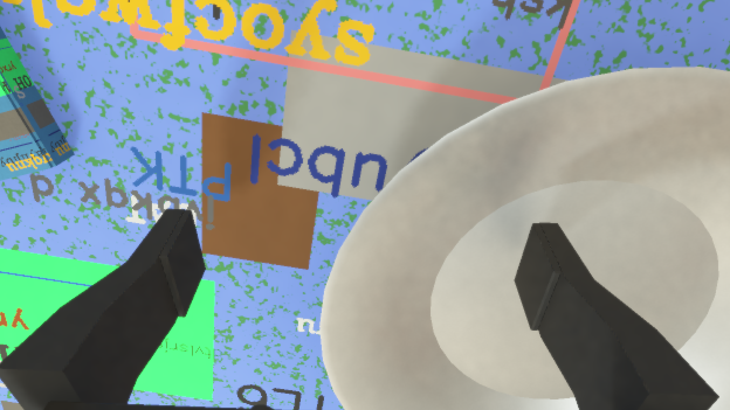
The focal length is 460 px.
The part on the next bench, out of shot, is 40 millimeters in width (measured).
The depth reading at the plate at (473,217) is 146 millimeters.
